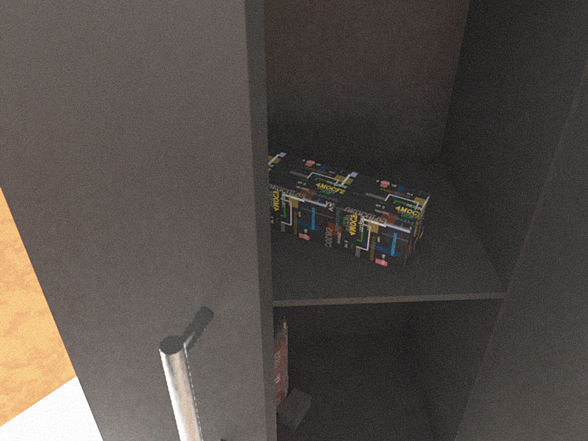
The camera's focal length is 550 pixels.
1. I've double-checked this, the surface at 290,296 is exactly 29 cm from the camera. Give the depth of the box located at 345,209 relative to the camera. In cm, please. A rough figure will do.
30 cm.
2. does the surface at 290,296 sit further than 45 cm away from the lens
No.
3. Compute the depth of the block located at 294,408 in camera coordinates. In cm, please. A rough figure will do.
44 cm.
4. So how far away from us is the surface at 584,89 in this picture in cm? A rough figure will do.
22 cm.
